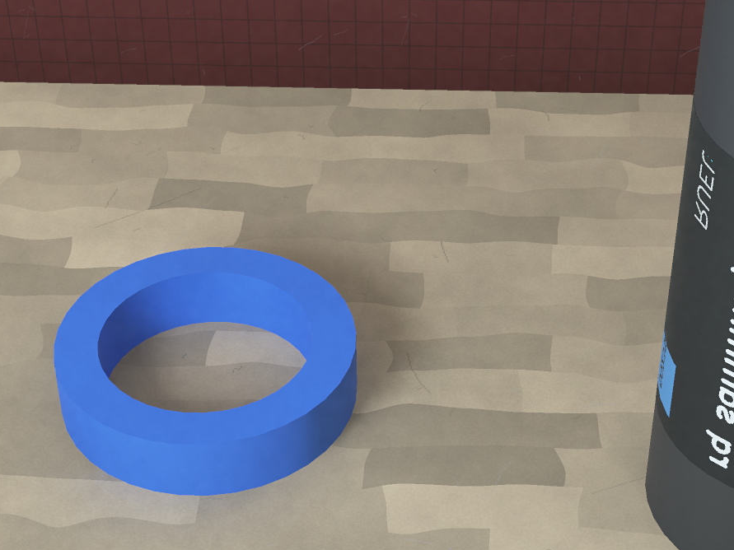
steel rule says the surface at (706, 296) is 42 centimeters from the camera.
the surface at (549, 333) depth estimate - 54.1 centimeters
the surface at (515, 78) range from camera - 89.7 centimeters
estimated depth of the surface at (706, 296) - 42 centimeters
